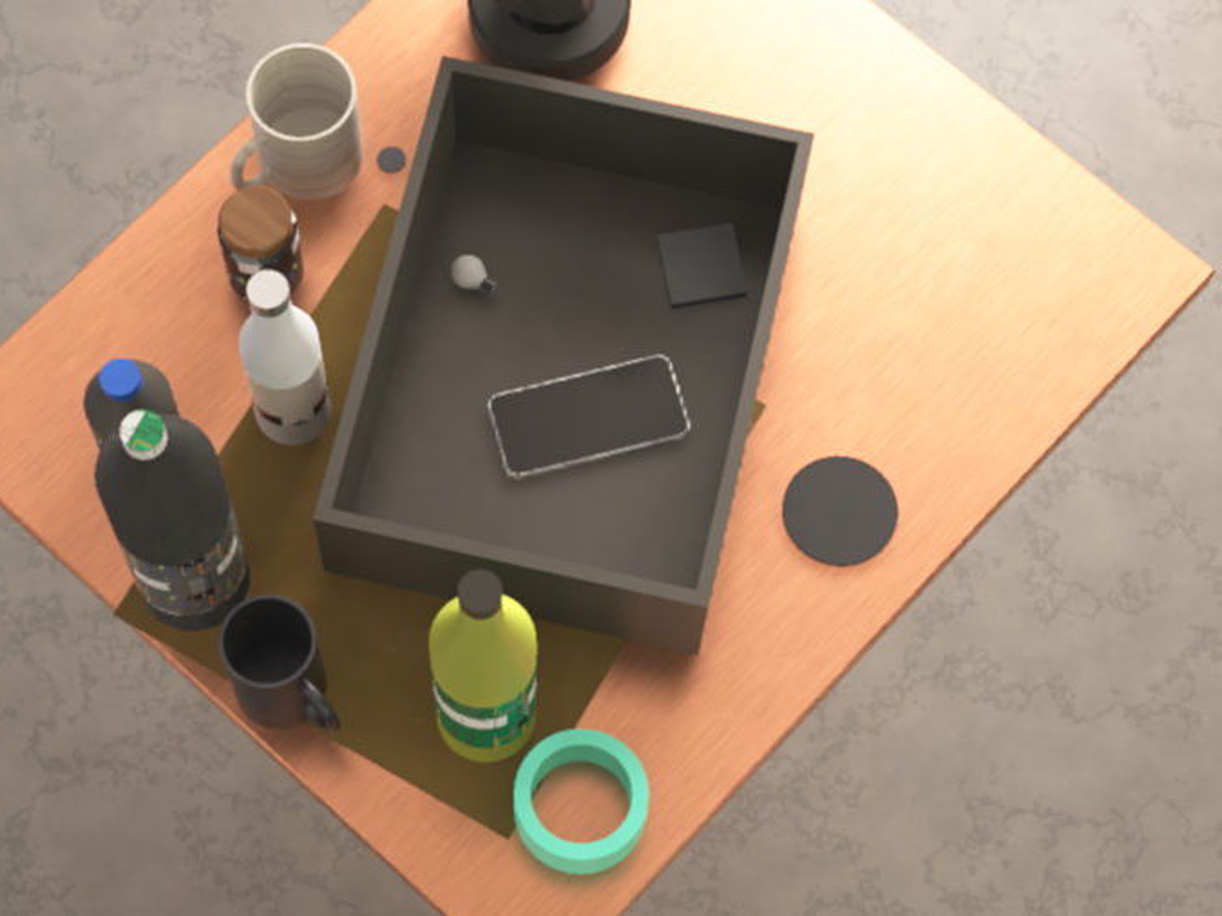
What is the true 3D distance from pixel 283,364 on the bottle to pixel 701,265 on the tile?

Approximately 1.3 ft

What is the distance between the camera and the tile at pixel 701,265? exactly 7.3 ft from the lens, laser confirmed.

7.3 ft

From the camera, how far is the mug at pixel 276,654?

Approximately 7 ft

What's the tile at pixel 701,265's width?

Approximately 0.2 ft

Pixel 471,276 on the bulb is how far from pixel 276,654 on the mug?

Approximately 1.1 ft

